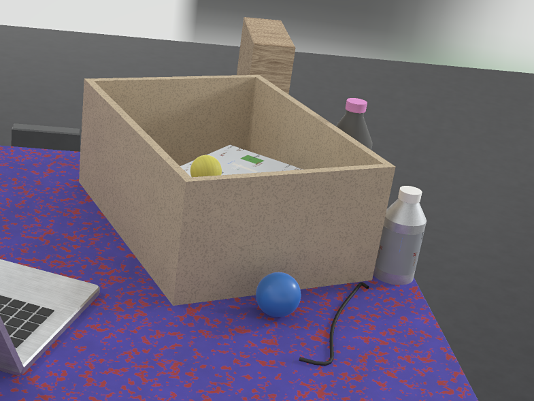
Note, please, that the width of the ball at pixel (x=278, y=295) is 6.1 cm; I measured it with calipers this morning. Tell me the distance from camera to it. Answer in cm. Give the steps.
True size = 6.1 cm (from the question)
Edges: (256, 294), (300, 294)
Size in pixels = 300 - 256 = 44 px
Focal length ~ 960 px
Depth = focal length * true size / size in pixels = 960 * 6.1 / 44 = 133.1 cm
